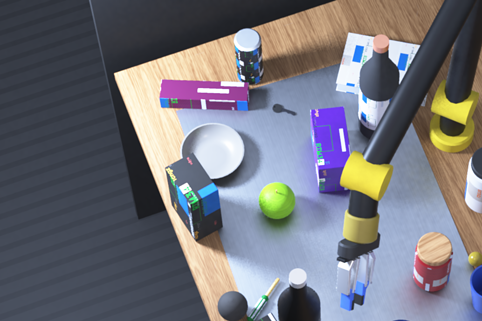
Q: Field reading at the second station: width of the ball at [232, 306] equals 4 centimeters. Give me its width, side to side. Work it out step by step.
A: Real size = 4.0 cm (your figure)
Answer: 4.0 cm
